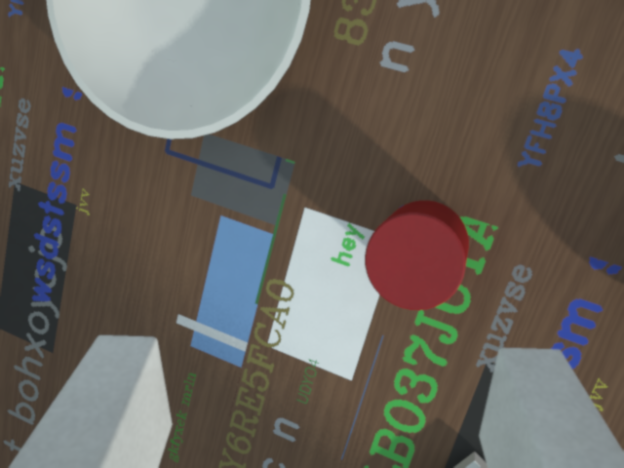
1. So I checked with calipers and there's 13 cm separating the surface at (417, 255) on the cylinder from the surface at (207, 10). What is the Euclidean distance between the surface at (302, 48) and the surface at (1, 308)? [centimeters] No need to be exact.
21
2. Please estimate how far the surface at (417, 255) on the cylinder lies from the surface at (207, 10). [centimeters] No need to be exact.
13
